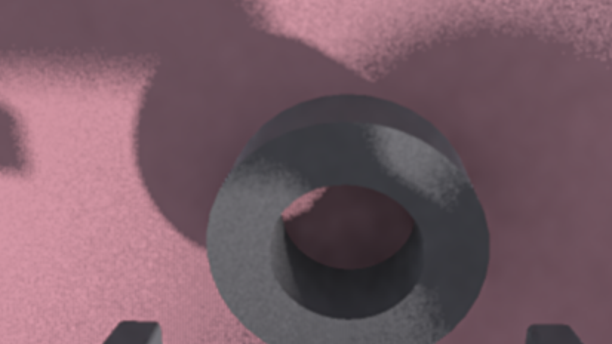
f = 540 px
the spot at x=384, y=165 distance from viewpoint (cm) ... 10.2
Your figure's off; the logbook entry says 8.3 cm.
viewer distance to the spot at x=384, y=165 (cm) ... 8.3
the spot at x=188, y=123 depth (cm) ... 10
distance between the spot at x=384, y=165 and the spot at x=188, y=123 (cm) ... 3.9
